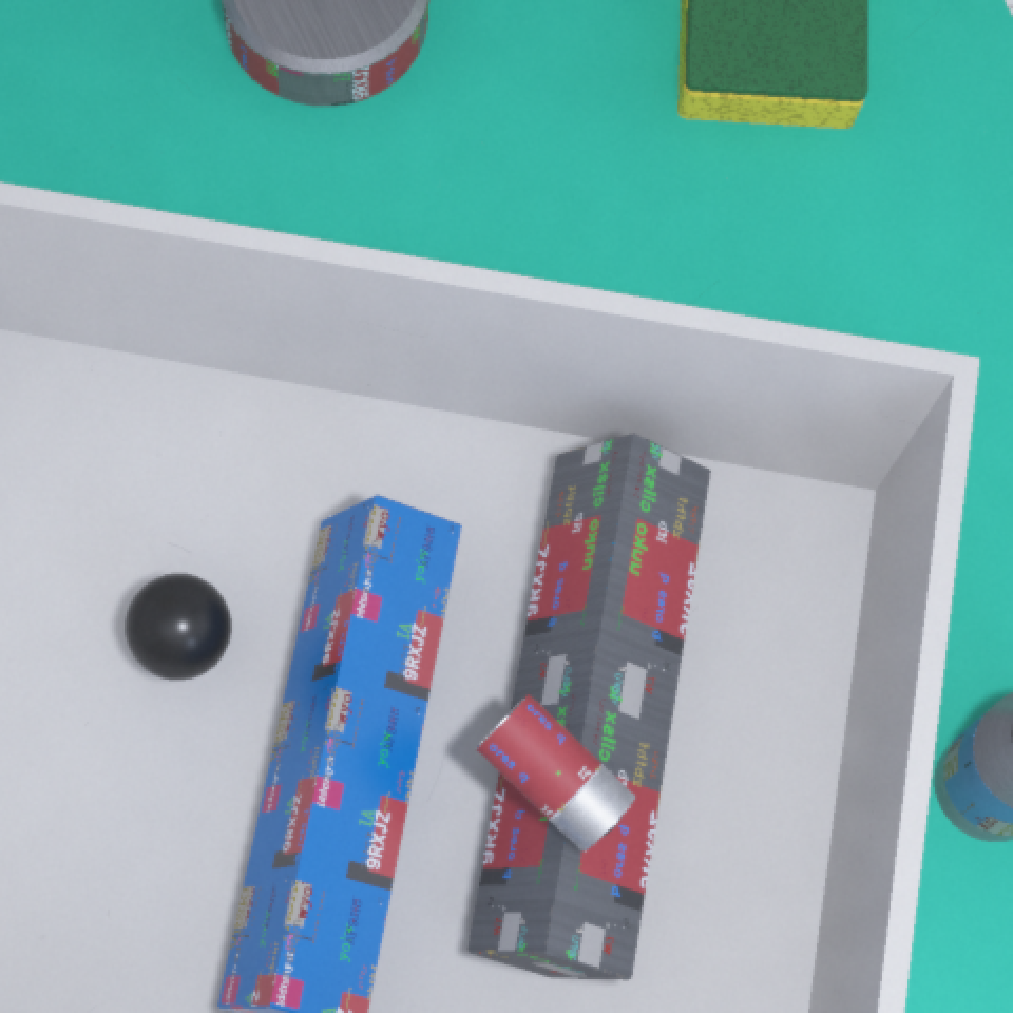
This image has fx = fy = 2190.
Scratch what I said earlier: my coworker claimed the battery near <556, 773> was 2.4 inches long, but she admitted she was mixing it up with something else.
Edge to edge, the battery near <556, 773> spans 1 inch.
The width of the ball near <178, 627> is 1.5 inches.
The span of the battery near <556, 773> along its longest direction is 2 inches.
